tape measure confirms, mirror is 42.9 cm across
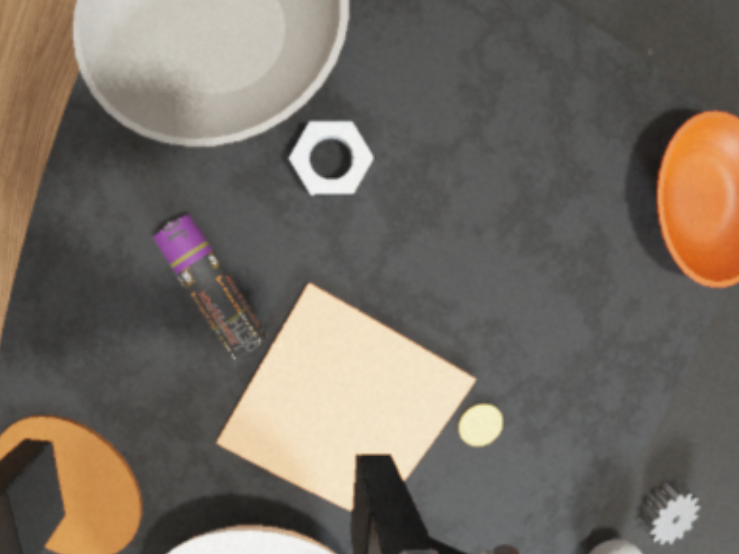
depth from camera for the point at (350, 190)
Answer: 24.2 cm.
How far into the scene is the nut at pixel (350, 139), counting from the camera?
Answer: 23.8 cm.
